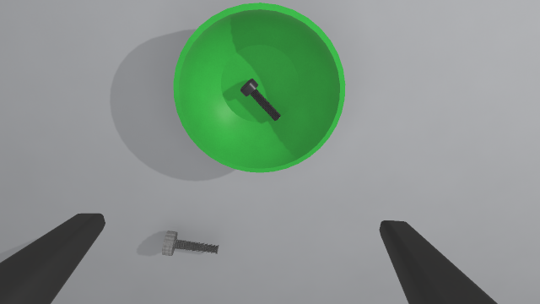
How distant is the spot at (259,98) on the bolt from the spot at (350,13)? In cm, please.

Somewhere around 7.6 centimeters.

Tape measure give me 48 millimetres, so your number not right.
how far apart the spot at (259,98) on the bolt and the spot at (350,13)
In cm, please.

The stated value is 4.8 centimeters.

